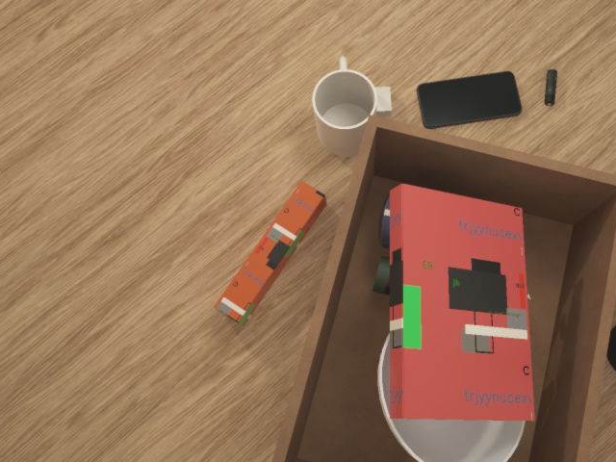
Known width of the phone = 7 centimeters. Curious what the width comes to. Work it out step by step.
Physical span = 7.0 cm, as given
Answer: 7.0 cm
